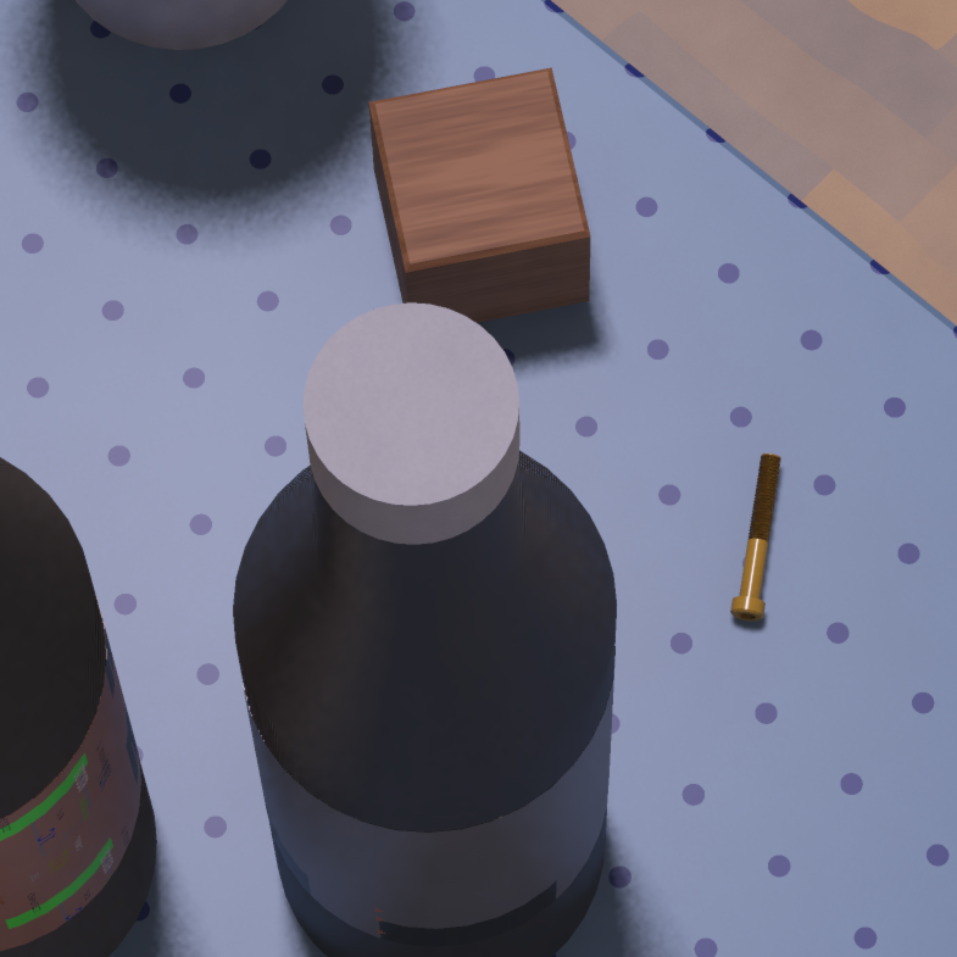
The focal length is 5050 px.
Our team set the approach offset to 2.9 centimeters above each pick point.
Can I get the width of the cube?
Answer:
About 3.6 centimeters across.
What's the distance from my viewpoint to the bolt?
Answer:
About 93.5 centimeters.
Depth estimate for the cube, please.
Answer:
It's about 92.4 centimeters away.
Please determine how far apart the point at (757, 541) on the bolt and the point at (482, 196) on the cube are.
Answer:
About 8.2 centimeters, straight-line.
